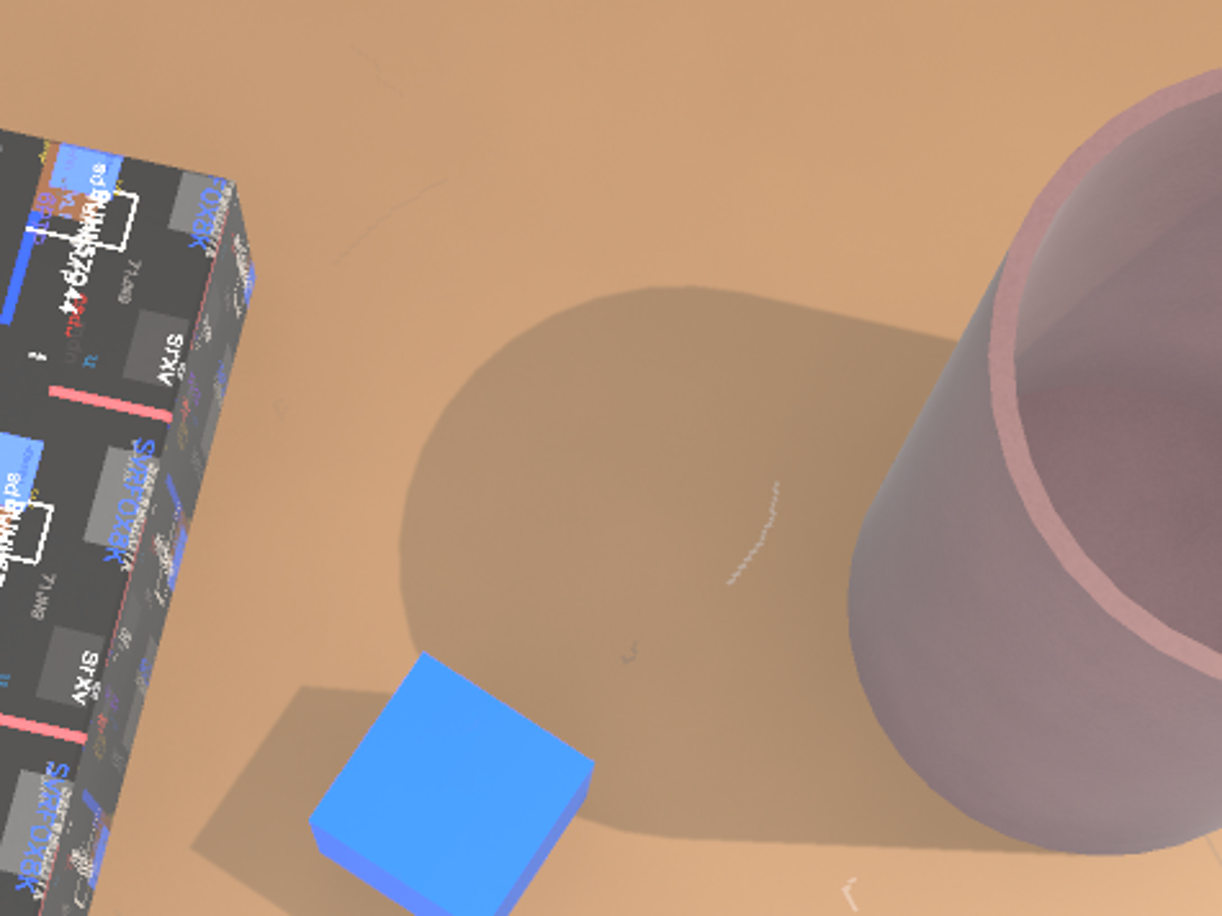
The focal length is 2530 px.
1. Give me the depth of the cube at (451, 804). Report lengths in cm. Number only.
37.5
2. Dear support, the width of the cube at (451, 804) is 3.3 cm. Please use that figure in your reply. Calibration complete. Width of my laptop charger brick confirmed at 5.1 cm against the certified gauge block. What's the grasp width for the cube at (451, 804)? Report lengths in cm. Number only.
3.3
